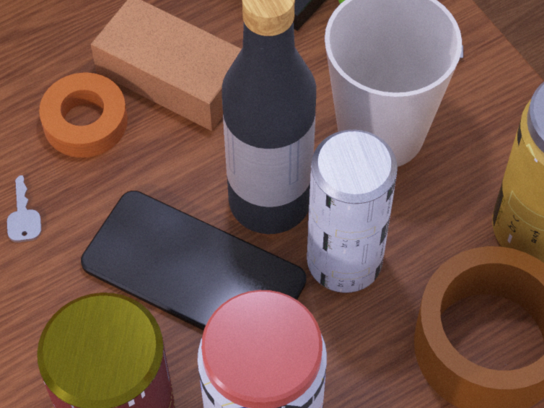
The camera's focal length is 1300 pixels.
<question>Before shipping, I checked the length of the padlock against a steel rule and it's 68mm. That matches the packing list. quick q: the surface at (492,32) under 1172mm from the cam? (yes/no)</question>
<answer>yes</answer>
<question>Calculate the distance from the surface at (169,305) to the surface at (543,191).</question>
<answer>263mm</answer>
